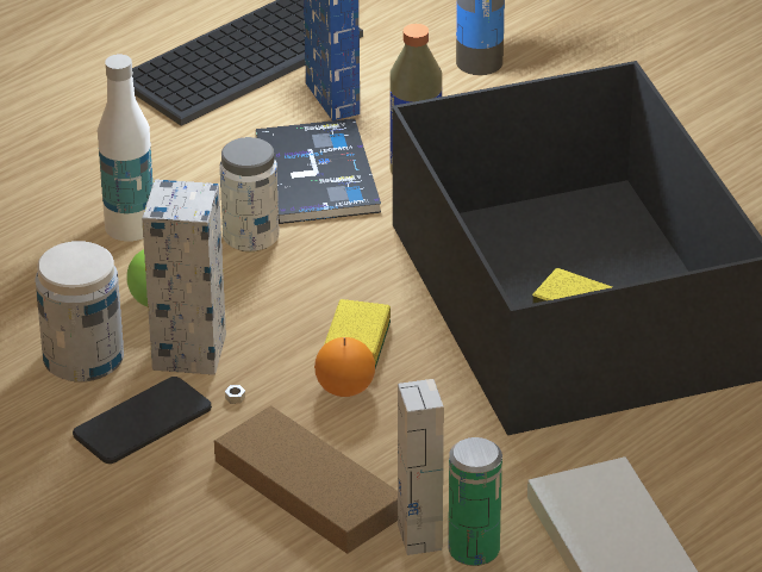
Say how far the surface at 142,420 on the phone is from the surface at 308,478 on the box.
approximately 22 cm
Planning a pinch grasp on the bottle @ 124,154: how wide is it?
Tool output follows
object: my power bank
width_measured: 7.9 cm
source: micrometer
approximately 6 cm
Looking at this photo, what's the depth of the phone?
approximately 318 cm
